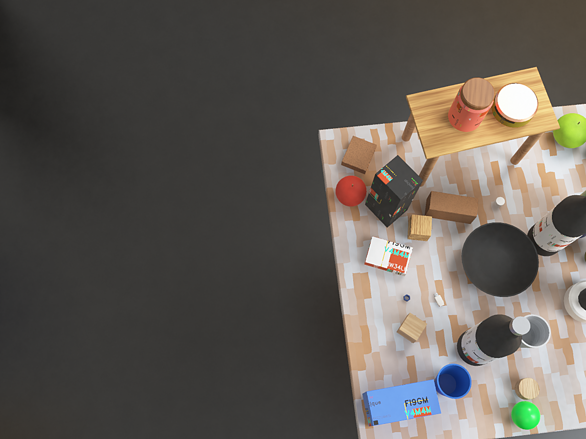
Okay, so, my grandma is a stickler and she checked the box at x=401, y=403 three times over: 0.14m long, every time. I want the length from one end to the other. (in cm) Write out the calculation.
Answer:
Actual size ≈ 14.0 cm (given)
No estimate is needed, so the answer is 14.0 cm.
